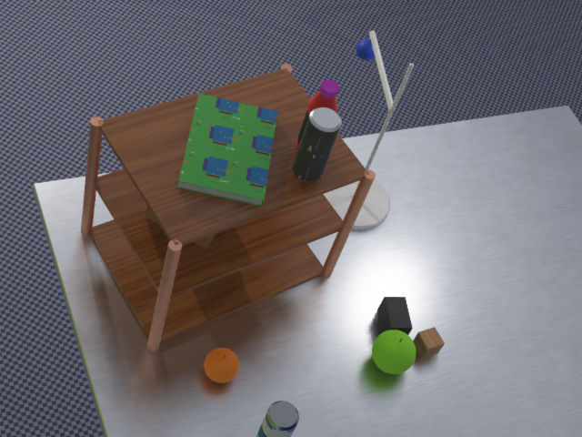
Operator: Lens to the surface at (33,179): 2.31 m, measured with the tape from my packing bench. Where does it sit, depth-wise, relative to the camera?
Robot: 2.31 m, going by the figure you gave.
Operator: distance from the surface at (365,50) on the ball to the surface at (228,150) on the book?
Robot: 0.39 m
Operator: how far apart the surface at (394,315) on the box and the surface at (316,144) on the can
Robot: 0.37 m
